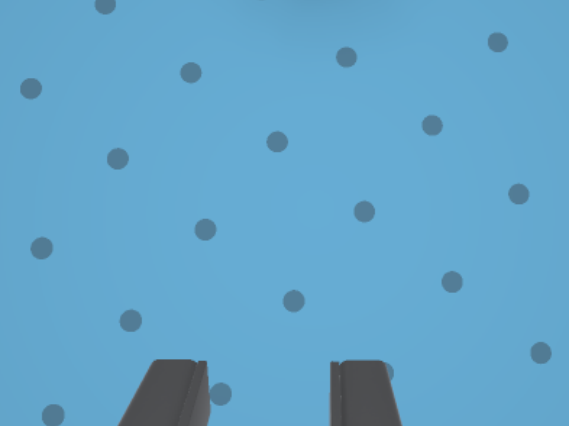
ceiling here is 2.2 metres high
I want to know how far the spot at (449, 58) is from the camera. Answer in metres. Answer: Depth: 0.207 metres.
